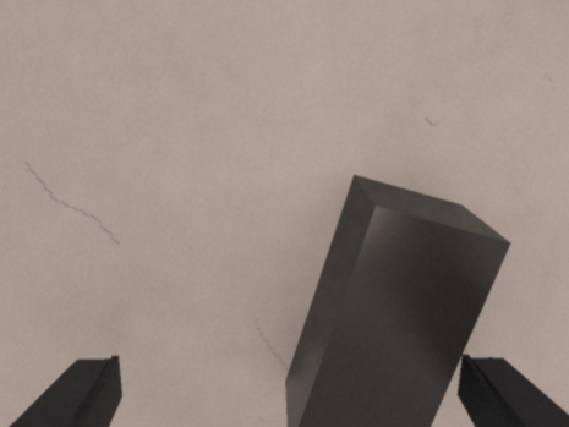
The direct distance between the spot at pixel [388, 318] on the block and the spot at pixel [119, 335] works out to 60 mm.
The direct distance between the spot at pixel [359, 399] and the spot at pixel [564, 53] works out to 74 mm.
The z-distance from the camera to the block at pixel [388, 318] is 88 mm.
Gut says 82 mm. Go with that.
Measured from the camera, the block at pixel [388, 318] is 88 mm away.
